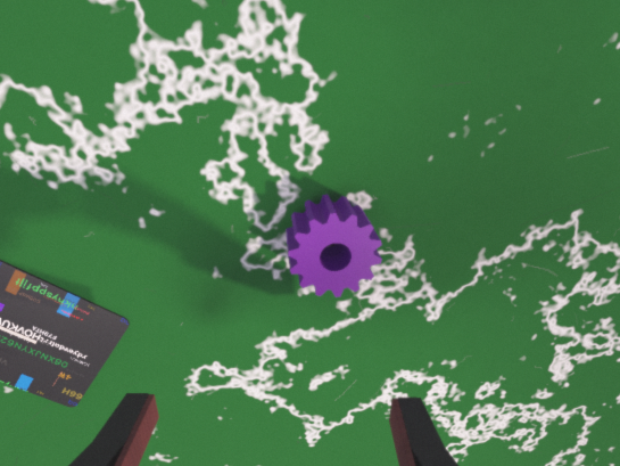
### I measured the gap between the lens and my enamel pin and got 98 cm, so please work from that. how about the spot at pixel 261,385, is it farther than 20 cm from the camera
Nope

